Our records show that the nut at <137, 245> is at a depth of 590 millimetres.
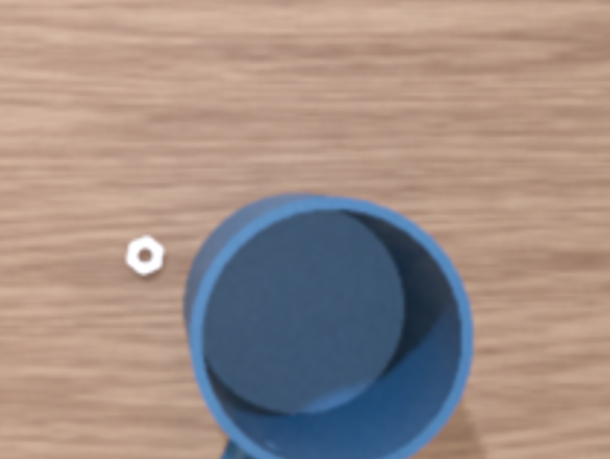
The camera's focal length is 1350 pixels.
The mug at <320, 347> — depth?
Depth: 602 millimetres.
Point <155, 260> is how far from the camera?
The depth is 591 millimetres.
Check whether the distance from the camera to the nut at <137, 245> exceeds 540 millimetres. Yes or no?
yes
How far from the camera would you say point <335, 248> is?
Depth: 601 millimetres.
